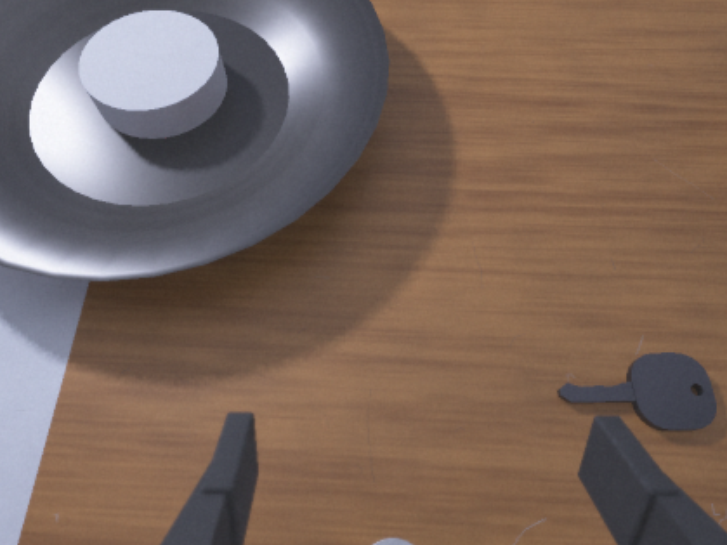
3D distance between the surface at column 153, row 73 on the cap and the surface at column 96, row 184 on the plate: 4.9 cm.
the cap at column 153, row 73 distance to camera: 20.5 cm.
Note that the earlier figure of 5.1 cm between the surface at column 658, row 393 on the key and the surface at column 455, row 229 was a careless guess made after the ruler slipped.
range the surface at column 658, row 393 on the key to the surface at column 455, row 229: 8.8 cm.
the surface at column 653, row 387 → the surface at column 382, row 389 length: 8.8 cm.
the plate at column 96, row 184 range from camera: 19.9 cm.
